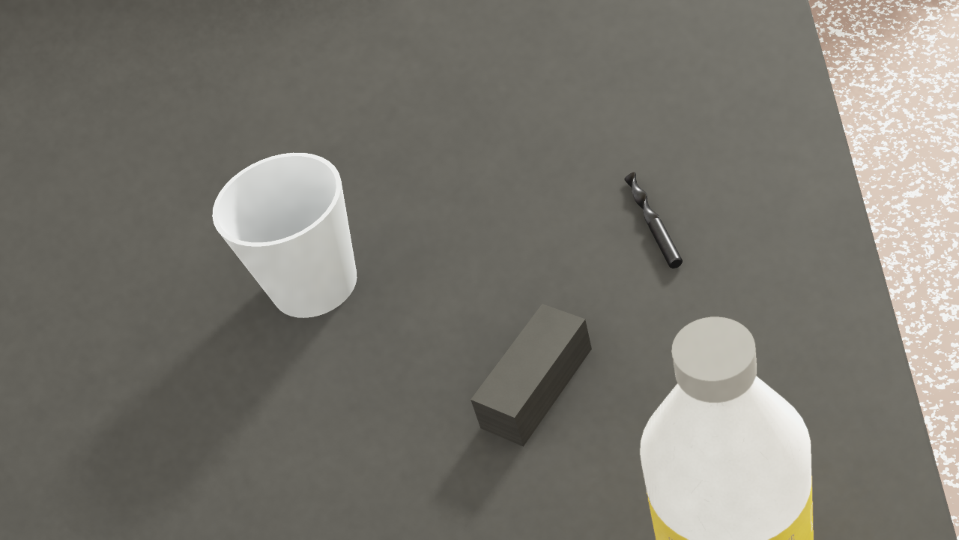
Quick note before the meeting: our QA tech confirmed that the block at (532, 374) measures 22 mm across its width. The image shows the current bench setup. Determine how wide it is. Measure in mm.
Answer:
22 mm
